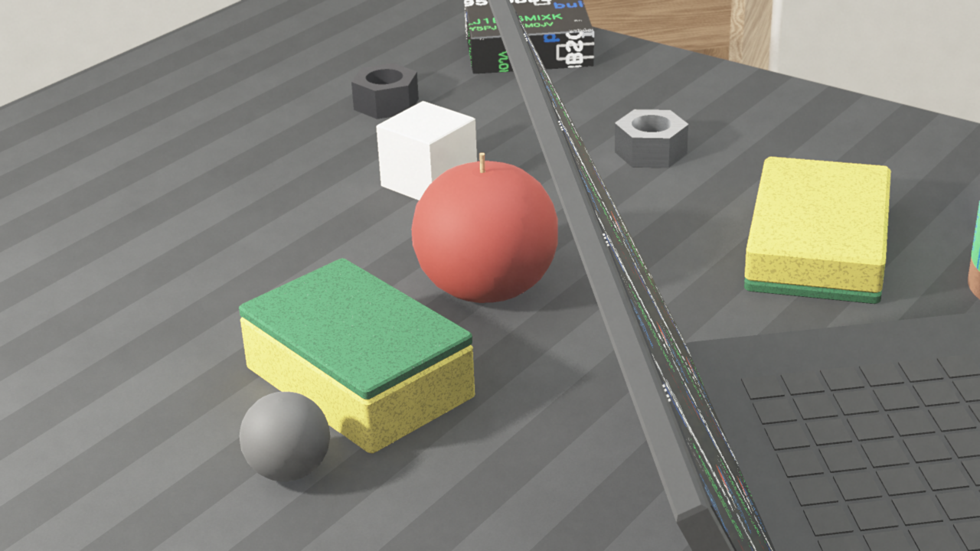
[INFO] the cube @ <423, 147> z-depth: 34.5 inches.
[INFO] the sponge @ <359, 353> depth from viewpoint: 27.6 inches.
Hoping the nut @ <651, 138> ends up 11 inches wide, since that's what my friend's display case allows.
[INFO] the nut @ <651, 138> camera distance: 36 inches.
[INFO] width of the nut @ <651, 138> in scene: 1.7 inches.
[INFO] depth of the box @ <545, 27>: 41.3 inches.
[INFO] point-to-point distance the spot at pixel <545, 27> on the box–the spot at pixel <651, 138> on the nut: 6.7 inches.
